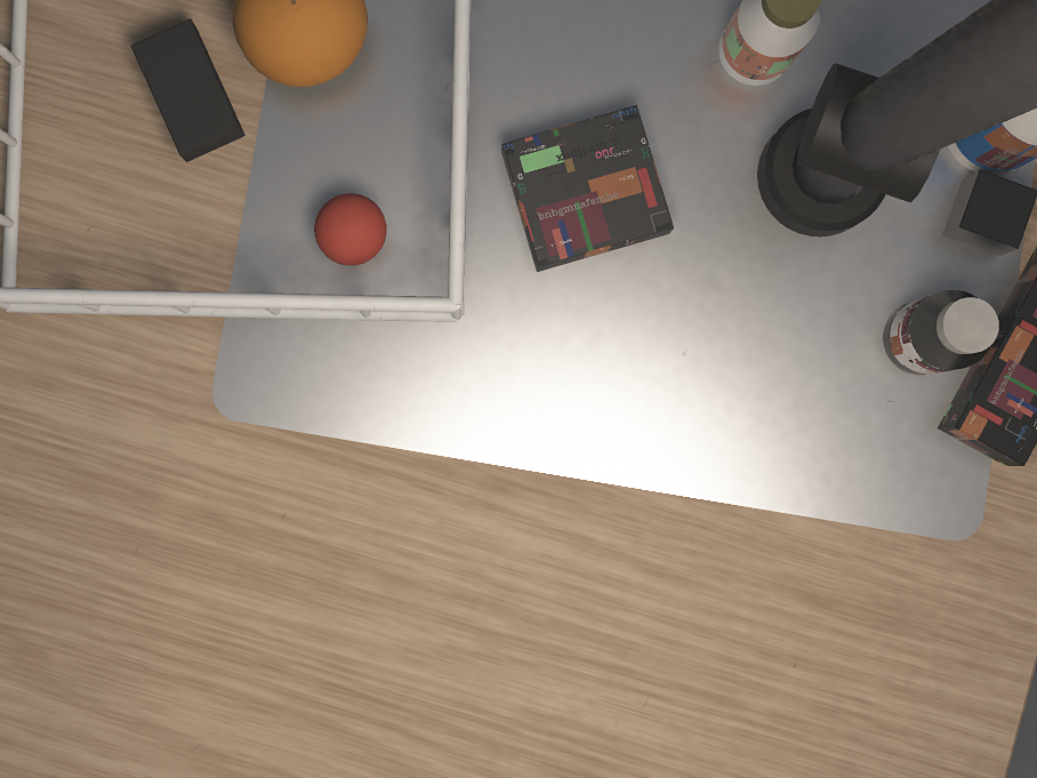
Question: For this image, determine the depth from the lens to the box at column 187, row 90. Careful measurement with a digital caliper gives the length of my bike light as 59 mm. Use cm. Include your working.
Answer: Actual size ≈ 7.7 cm
Edge pixels: (161, 31), (214, 149)
Size in pixels = √((214 - 161)² + (149 - 31)²) = 129 px
Focal length ≈ 1690 px
Distance = focal length × actual size / size in pixels = 1690 × 7.7 / 129 = 100.9 cm
